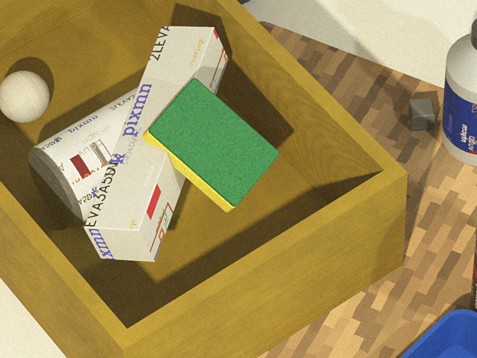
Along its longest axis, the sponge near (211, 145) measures 0.09 m.
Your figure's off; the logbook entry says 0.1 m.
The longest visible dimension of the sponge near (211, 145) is 0.1 m.
